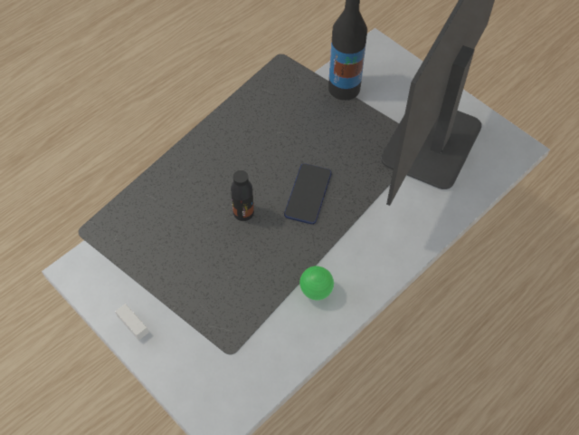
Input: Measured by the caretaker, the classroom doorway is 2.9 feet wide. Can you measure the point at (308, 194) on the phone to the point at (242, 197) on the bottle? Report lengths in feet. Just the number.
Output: 0.6
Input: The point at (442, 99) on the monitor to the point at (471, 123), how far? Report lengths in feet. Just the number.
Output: 0.7
